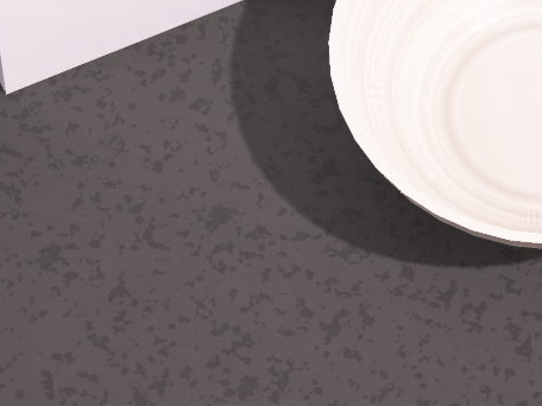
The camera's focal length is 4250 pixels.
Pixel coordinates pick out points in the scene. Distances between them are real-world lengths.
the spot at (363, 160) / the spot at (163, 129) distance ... 0.058 m.
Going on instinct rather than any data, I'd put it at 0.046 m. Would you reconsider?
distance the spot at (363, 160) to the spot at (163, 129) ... 0.058 m.
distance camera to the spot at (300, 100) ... 1.215 m.
